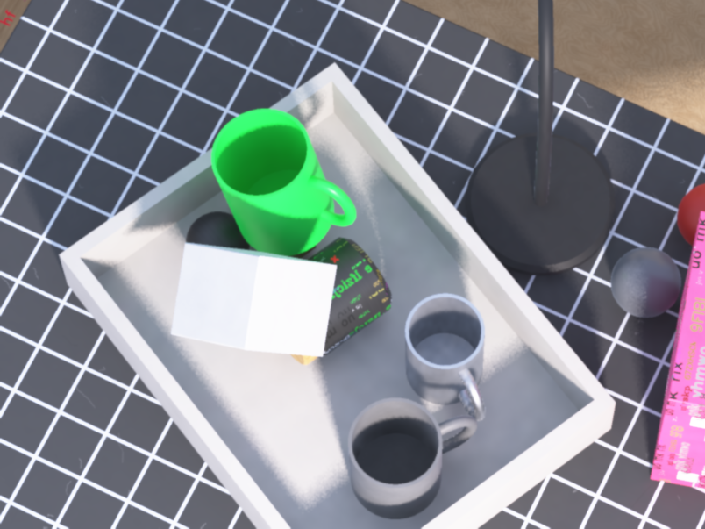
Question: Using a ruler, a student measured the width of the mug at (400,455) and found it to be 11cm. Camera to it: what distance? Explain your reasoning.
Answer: Actual span = 11.0 cm (as stated)
Edges: (353, 423), (441, 476)
Apparent span = √((441 - 353)² + (476 - 423)²) = 103 px
Focal length ≈ 3340 px
Distance from the camera = focal length · actual span / apparent span = 3340 · 11.0 / 103 = 356.7 cm
